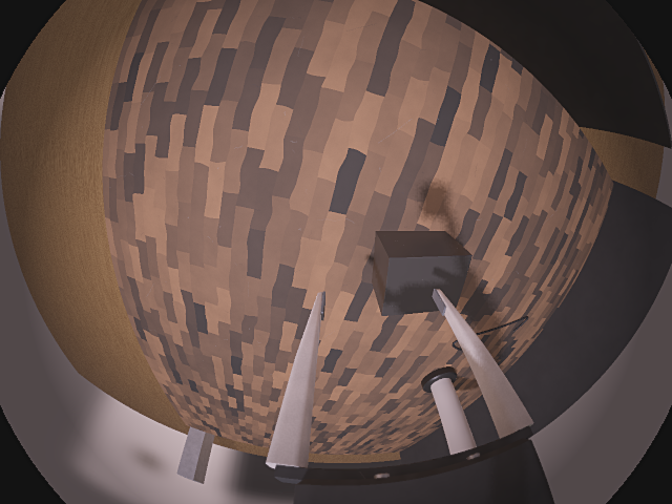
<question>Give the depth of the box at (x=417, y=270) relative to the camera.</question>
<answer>0.23m</answer>
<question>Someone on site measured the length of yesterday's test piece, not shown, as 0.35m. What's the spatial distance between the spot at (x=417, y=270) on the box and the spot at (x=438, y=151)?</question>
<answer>0.148m</answer>
